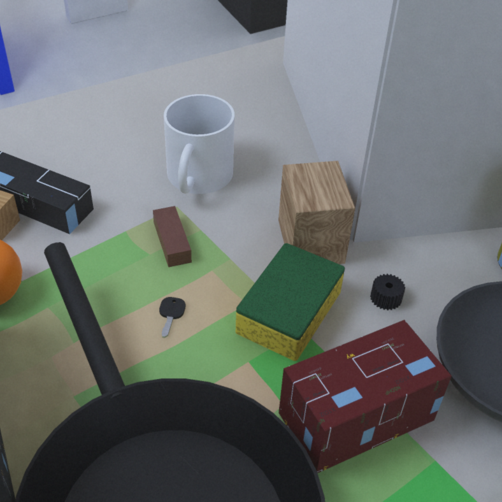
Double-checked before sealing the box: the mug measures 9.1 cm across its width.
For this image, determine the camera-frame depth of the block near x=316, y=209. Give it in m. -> 0.894
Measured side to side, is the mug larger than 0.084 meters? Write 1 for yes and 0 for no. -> 1
